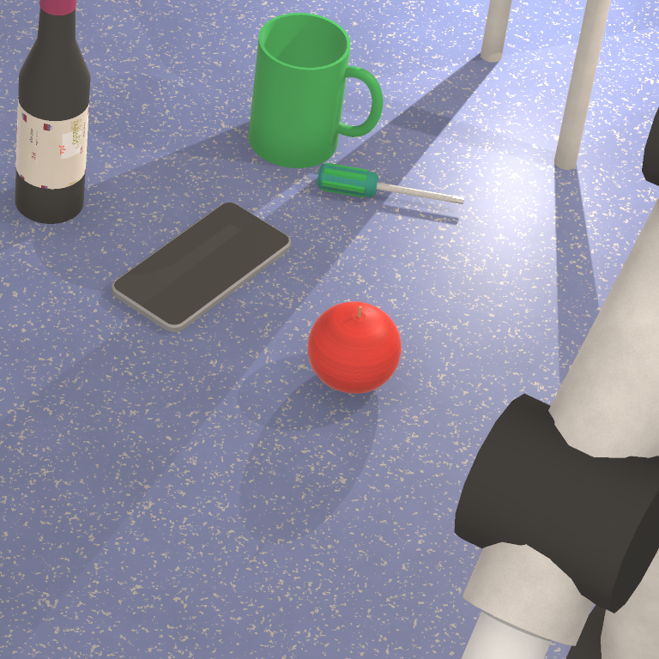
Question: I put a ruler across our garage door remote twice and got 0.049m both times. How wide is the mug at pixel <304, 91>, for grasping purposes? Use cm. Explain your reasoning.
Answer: Distance ≈ 248.4 cm
Edges: (254, 85), (382, 99)
Size in the image = √((382 − 254)² + (99 − 85)²) = 129 px
Focal length ≈ 2830 px
True size = distance × size in the image / focal length = 248.4 × 129 / 2830 = 11.3 cm
